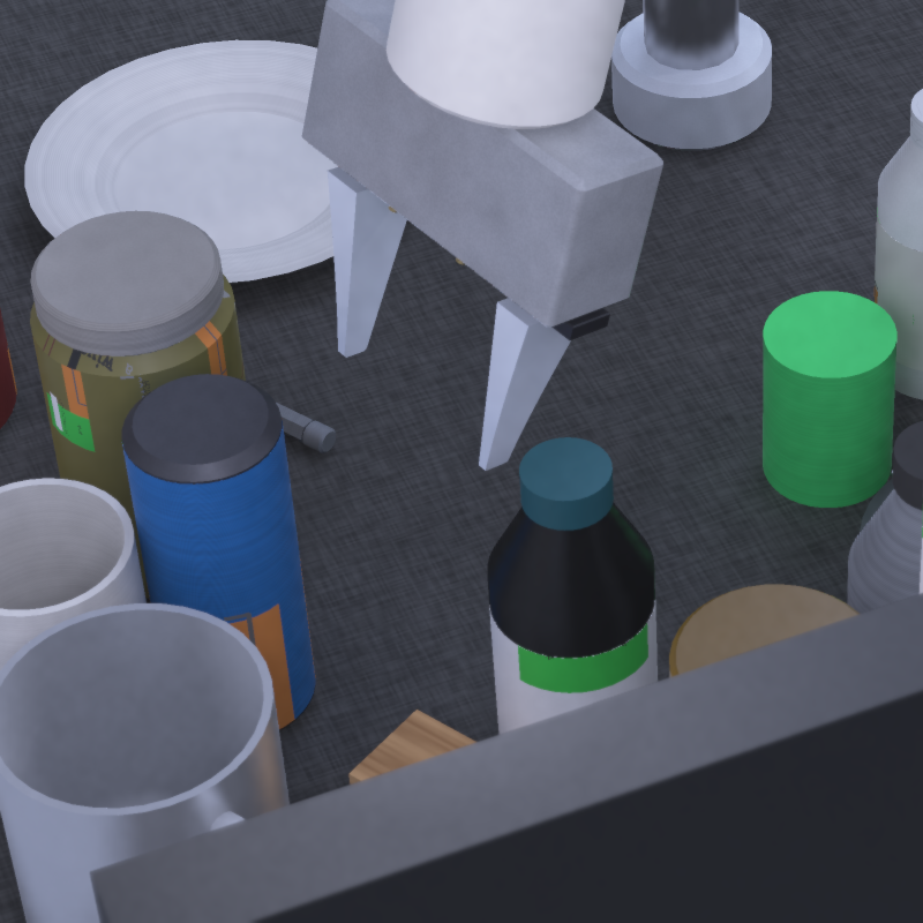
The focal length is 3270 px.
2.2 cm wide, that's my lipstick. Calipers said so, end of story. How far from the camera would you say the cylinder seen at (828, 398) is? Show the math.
Actual size ~ 4.9 cm
Opposite edges: (763, 399), (893, 399)
Size in the image = 893 - 763 = 130 px
Distance = focal length * actual size / size in the image = 3270 * 4.9 / 130 = 123.3 cm
